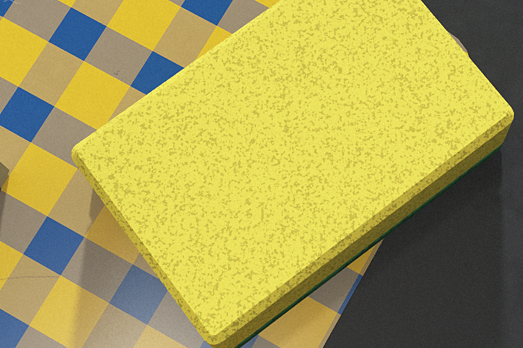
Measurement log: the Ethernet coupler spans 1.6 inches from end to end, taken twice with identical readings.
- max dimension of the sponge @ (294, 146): 3.8 inches
